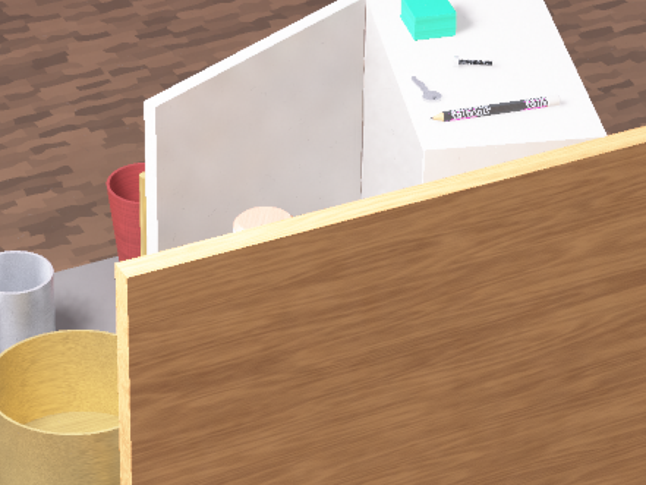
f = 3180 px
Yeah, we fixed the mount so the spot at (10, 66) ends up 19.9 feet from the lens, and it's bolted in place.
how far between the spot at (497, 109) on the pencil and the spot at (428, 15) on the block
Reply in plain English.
0.6 feet
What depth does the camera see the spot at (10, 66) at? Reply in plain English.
The depth is 19.9 feet.
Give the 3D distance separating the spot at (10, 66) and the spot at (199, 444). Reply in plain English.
Straight line: 11.3 feet.
